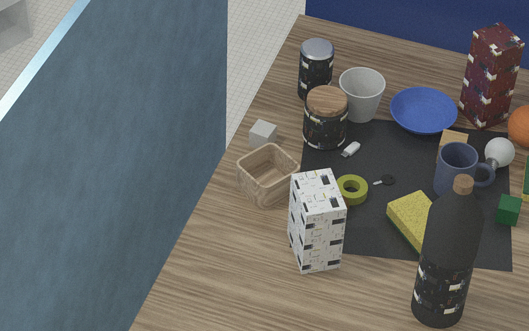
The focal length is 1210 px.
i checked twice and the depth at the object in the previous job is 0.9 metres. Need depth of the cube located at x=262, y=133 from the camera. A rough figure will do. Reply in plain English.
The camera is separated from the cube located at x=262, y=133 by 2.3 metres.
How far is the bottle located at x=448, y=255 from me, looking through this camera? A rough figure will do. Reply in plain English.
The depth of the bottle located at x=448, y=255 is 1.9 metres.
